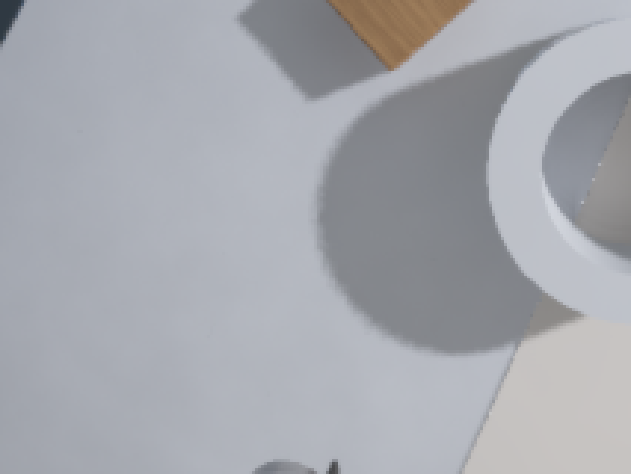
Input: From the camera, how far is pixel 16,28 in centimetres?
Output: 42.7 centimeters
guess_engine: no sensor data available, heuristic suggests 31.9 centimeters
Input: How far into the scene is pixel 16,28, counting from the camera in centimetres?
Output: 42.7 centimeters
